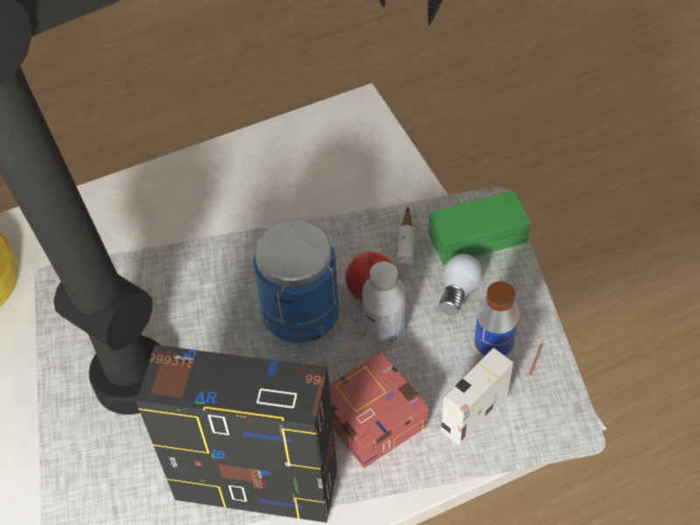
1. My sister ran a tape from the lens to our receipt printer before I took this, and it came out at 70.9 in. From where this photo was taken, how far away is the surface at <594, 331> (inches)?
76.5 in
